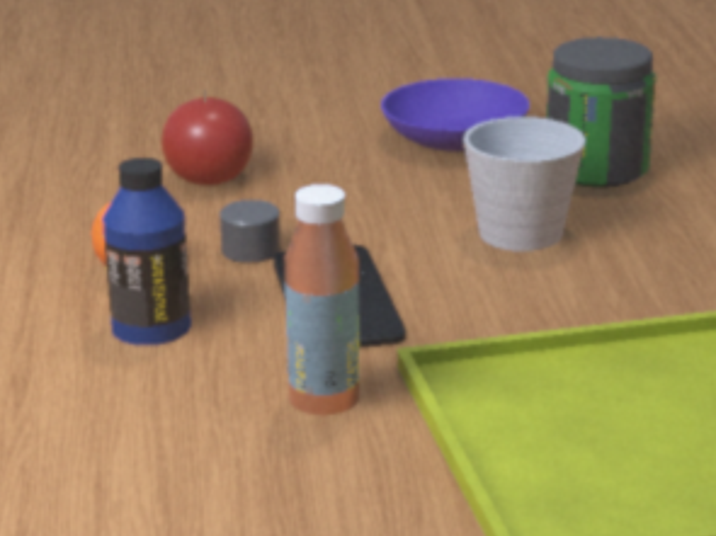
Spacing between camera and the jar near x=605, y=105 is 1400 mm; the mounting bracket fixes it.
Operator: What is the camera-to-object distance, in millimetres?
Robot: 1400 mm
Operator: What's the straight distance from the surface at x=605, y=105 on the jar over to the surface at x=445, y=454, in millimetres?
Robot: 439 mm
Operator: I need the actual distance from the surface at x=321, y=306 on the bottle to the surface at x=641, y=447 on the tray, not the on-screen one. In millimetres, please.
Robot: 212 mm
